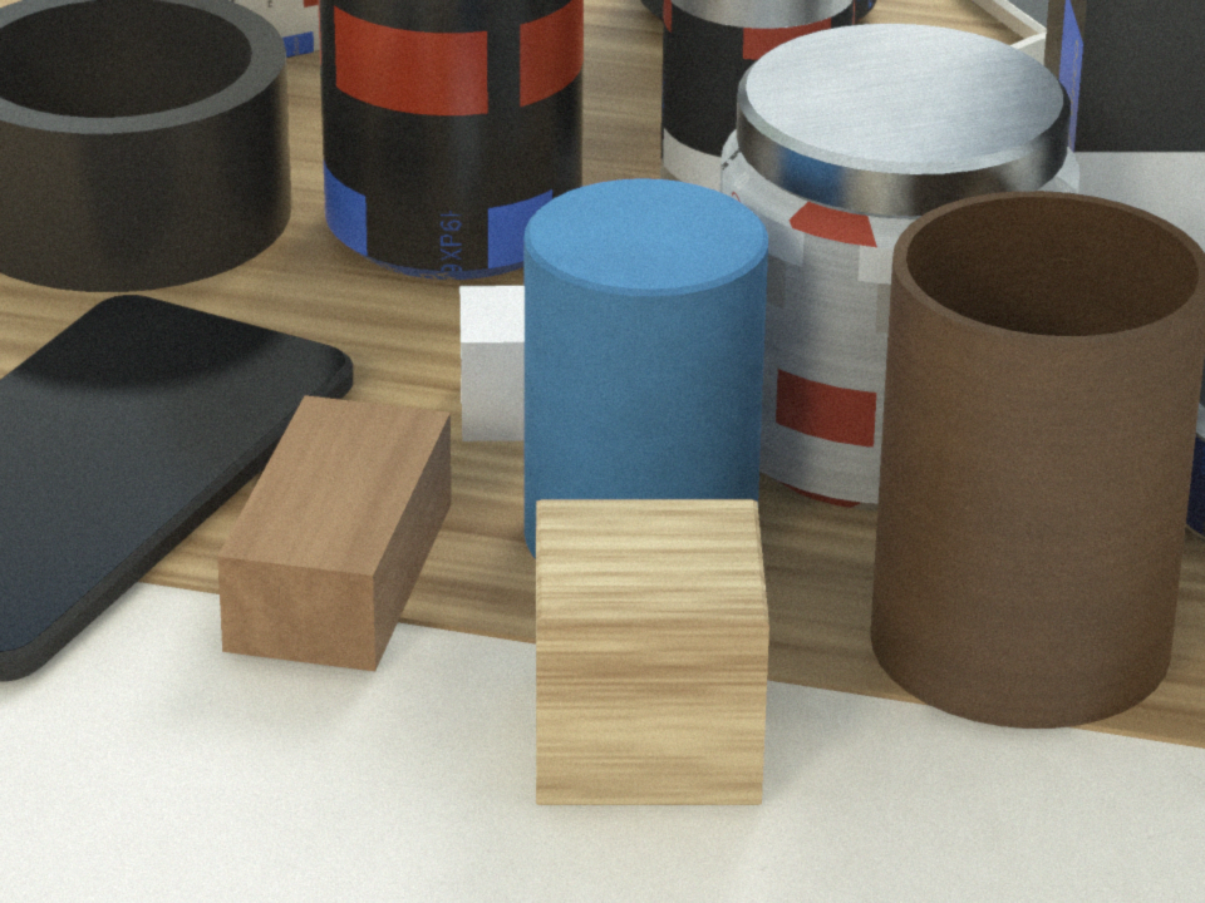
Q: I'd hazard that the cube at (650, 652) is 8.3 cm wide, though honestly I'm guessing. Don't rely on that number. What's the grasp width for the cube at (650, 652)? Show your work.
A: Depth ≈ 78.5 cm
Edge pixels: (536, 652), (767, 652)
Span in pixels = 767 − 536 = 231 px
Focal length ≈ 3690 px
Real span = depth × span in pixels / focal length = 78.5 × 231 / 3690 = 4.9 cm
